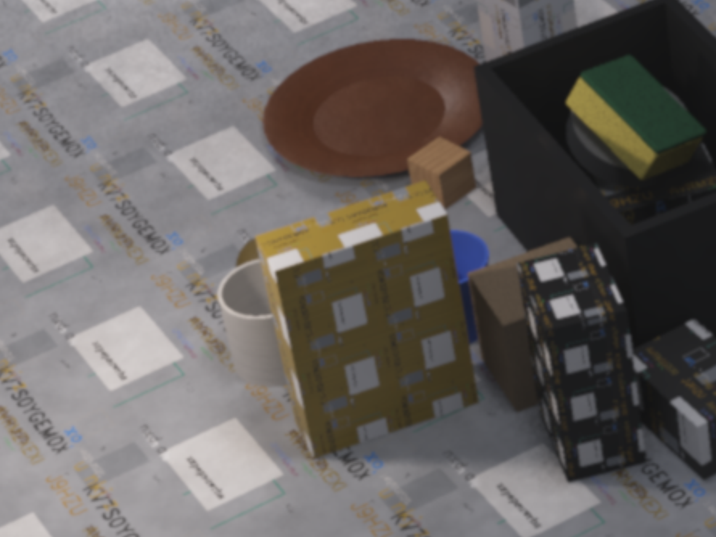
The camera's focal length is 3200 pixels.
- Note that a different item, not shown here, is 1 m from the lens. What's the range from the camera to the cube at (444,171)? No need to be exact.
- 3 m.
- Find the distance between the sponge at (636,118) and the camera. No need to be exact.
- 2.8 m.
